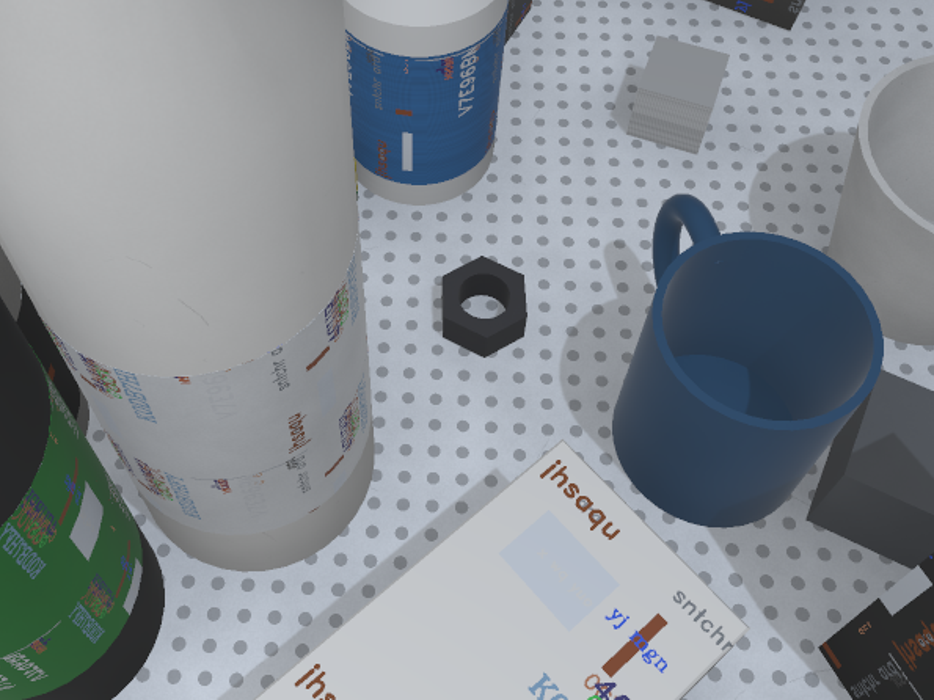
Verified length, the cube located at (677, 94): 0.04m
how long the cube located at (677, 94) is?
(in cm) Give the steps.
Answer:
True size ≈ 4.0 cm (your figure)
Answer: 4.0 cm
